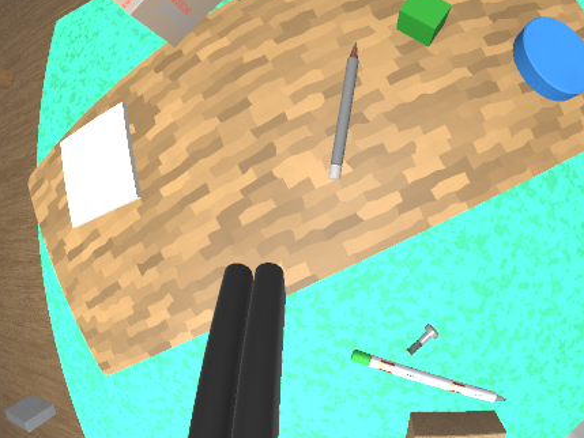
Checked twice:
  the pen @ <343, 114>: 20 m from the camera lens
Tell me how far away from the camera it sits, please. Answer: About 19.9 centimetres, going by the photo. Is 20 m a typo?
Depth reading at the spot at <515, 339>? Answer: 18.6 centimetres.
